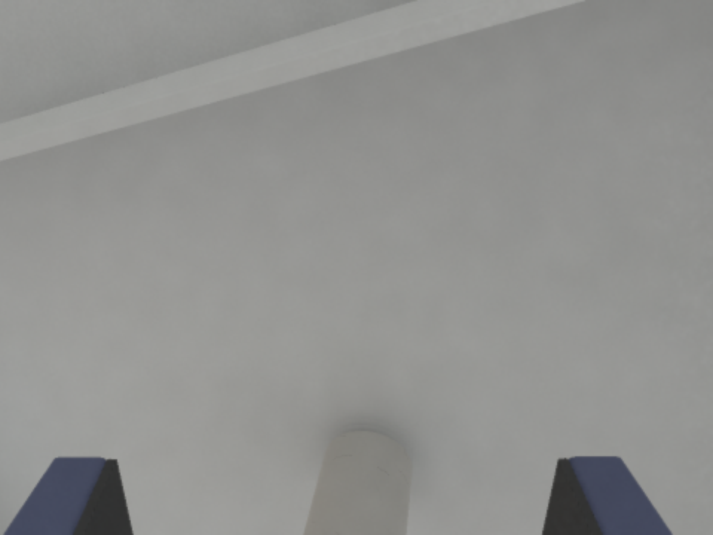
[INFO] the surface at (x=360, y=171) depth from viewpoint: 12.2 centimeters
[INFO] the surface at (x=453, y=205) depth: 12.3 centimeters
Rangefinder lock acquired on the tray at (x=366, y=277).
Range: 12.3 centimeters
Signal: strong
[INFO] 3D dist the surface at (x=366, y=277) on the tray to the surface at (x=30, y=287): 7.7 centimeters
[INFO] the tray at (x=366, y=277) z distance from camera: 12.3 centimeters
